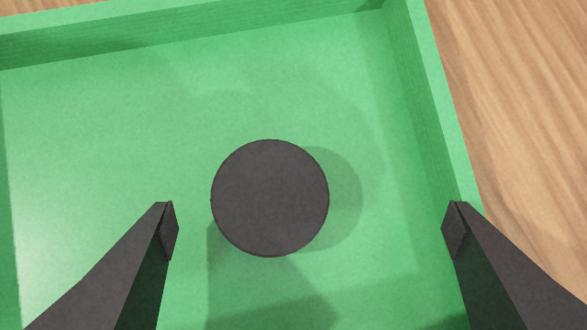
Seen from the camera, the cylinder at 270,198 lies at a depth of 15.1 centimeters.
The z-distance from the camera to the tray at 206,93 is 18 centimeters.
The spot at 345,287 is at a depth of 16.8 centimeters.
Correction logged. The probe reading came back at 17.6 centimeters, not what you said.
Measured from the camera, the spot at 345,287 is 17.6 centimeters away.
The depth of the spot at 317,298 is 17.5 centimeters.
